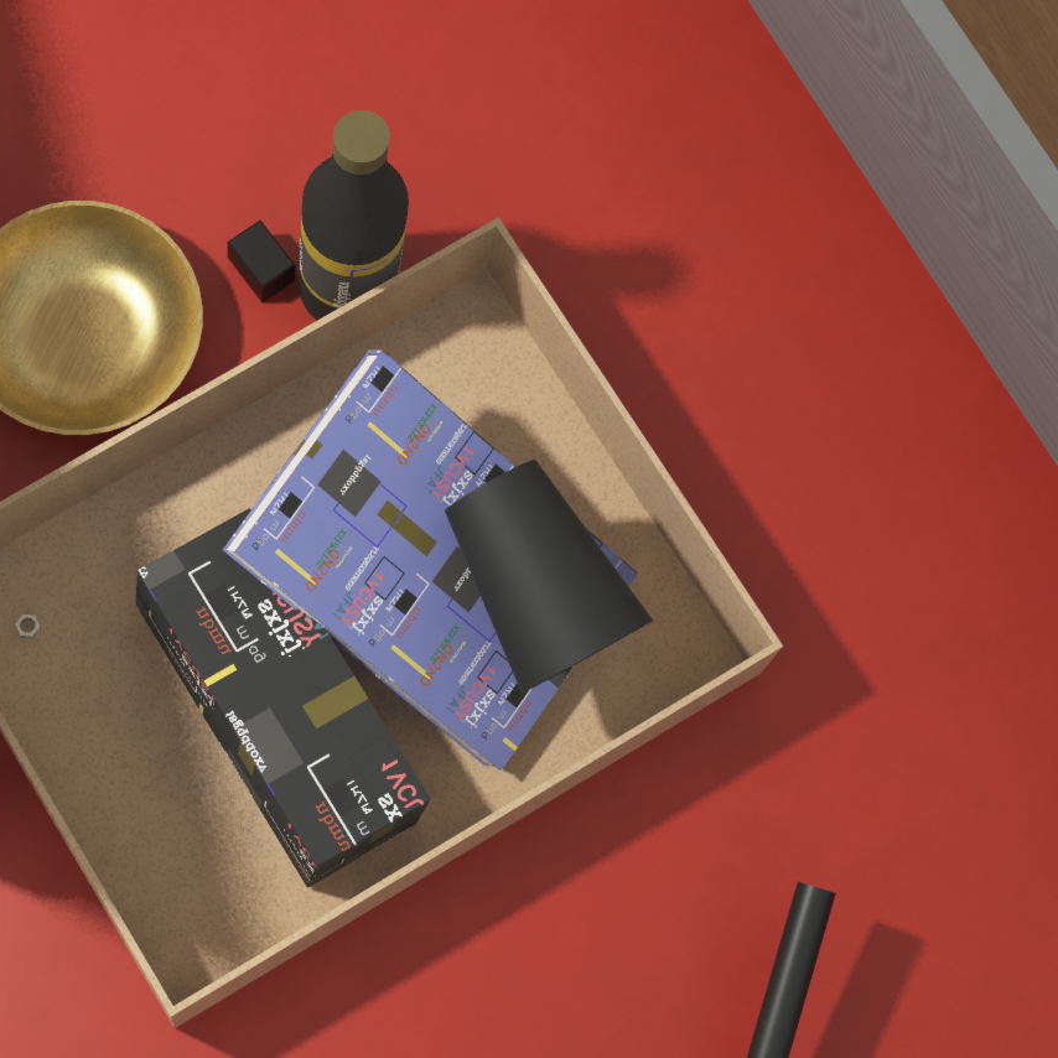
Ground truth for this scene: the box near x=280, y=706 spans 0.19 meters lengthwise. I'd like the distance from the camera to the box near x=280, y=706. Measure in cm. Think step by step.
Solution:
Physical size = 19.0 cm, as given
Edge pixels: (187, 543), (372, 849)
Apparent size = √((372 - 187)² + (849 - 543)²) = 358 px
Focal length ≈ 2800 px
Depth = focal length · physical size / apparent size = 2800 · 19.0 / 358 = 148.6 cm
